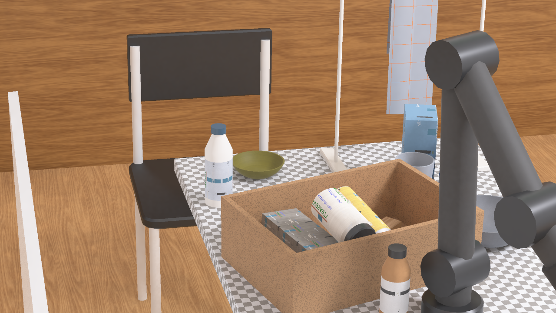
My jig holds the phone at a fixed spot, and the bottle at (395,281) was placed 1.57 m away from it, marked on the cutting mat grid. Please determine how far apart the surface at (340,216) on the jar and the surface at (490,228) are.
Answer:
0.33 m
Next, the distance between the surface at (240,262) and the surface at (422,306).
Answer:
Straight line: 0.27 m.
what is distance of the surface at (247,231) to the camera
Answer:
The depth is 1.67 m.
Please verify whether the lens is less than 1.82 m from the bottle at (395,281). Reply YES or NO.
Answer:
YES
